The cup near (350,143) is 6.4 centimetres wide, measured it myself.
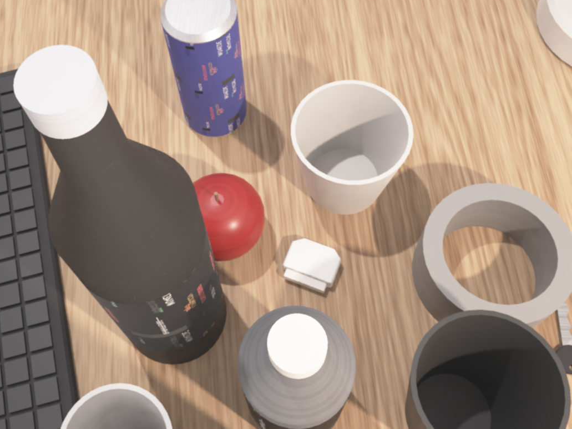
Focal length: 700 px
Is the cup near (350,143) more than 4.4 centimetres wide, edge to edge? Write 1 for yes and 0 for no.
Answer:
1
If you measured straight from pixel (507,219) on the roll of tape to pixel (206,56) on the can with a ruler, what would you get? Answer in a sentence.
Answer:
It comes to 19 centimetres.
